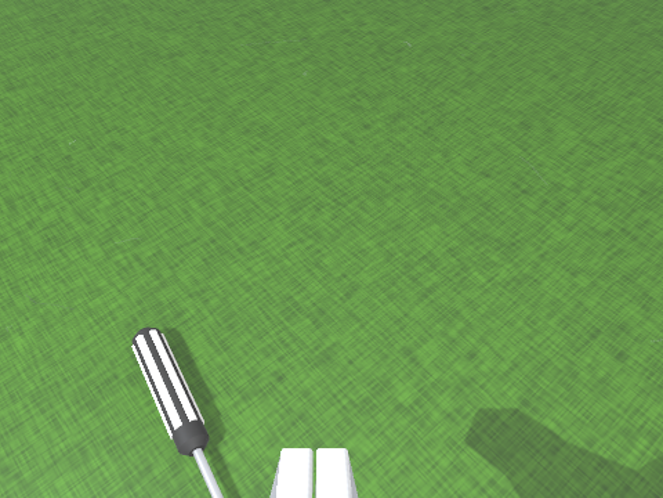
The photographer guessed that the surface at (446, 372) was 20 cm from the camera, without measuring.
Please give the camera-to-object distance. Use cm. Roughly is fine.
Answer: 26
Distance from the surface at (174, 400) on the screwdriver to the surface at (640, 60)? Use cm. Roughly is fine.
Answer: 36
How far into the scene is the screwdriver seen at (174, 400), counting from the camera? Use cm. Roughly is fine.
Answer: 24
